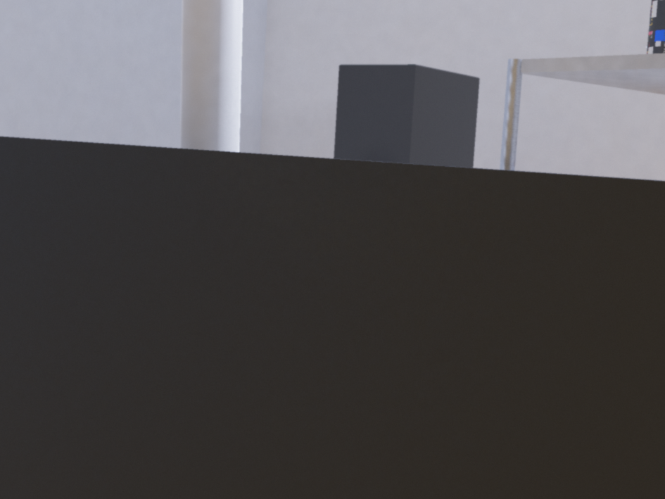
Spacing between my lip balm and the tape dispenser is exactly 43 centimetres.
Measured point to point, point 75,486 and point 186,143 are 39 centimetres apart.
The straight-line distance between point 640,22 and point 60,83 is 267 centimetres.
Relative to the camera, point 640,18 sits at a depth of 440 centimetres.
